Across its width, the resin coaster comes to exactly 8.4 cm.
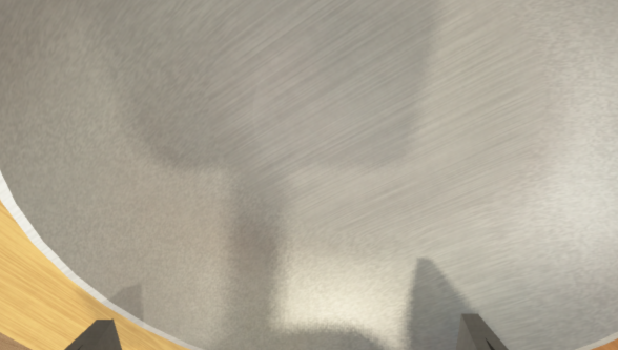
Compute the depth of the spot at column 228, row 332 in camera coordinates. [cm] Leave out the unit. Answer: 15.6
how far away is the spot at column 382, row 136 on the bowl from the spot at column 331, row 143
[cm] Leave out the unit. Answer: 1.4
